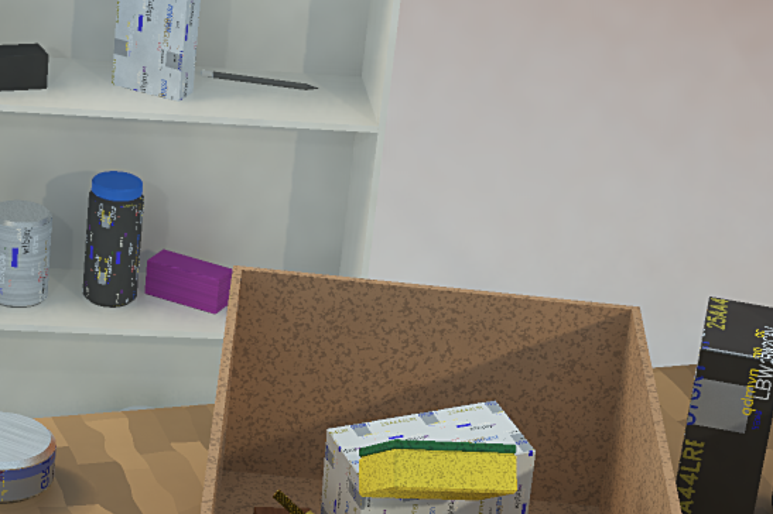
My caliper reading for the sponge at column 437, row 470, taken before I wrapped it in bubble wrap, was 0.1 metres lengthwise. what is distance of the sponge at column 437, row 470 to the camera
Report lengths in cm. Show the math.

Physical size ≈ 10.0 cm, as given
Opposite edges: (359, 467), (515, 472)
Size in pixels = √((515 − 359)² + (472 − 467)²) = 156 px
Focal length ≈ 2600 px
Depth = focal length × physical size / size in pixels = 2600 × 10.0 / 156 = 166.7 cm
